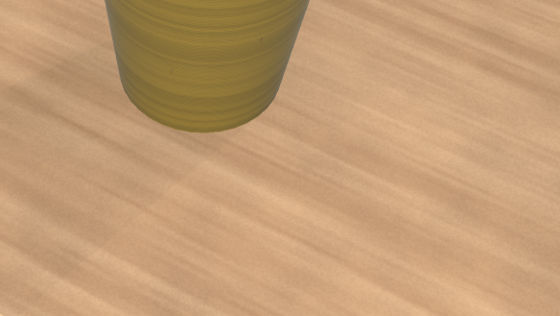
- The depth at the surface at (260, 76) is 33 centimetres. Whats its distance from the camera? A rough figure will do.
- 33 centimetres
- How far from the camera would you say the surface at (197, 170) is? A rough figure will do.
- Roughly 34 centimetres
